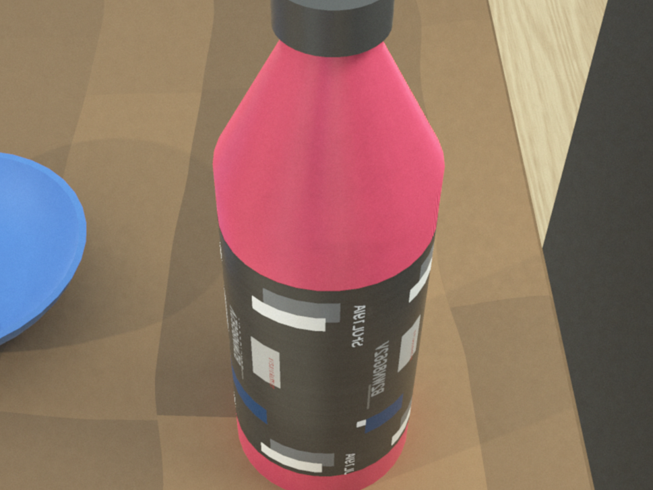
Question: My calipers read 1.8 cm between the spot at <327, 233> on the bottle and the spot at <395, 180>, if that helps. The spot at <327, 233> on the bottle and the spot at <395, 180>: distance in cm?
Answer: 1.8

